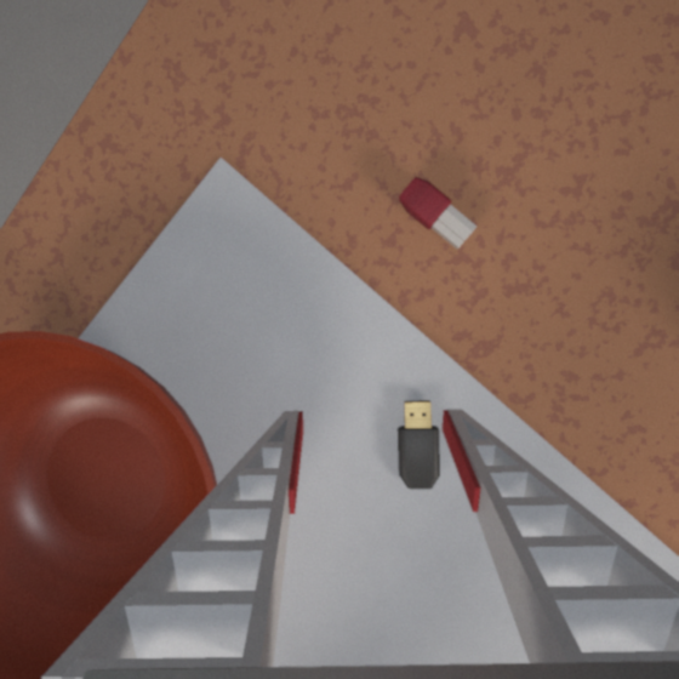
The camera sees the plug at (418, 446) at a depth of 221 mm.
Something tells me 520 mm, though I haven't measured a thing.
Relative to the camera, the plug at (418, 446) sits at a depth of 221 mm.
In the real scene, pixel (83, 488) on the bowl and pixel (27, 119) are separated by 1027 mm, point to point.
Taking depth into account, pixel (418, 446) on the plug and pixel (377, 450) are 21 mm apart.
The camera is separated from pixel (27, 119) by 983 mm.
